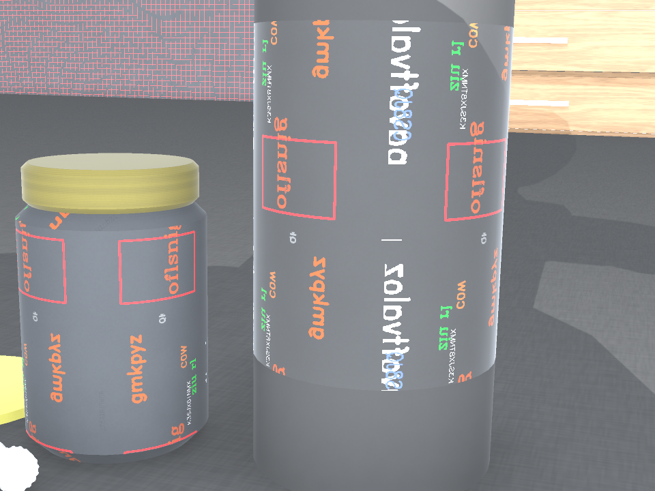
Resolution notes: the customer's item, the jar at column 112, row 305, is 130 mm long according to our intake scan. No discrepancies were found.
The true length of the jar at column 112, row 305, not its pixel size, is 130 mm.
